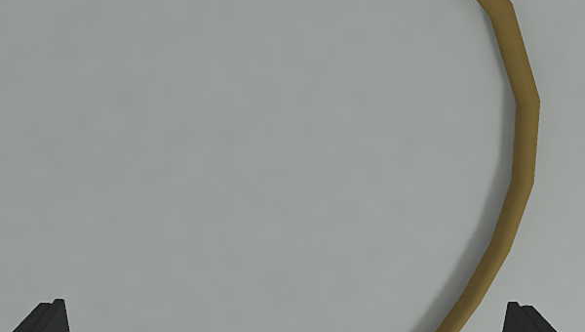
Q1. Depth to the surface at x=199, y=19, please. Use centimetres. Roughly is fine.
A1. 15 cm.

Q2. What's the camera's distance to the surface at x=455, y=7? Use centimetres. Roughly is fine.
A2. 15 cm.

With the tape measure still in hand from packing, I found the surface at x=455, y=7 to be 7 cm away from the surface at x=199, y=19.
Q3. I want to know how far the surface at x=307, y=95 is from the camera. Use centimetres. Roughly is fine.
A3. 16 cm.

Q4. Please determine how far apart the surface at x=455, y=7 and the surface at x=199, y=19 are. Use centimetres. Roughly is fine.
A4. 7 cm.

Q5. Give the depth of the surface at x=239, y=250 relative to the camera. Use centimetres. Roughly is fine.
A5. 18 cm.

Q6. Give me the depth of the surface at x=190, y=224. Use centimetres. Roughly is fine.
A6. 17 cm.

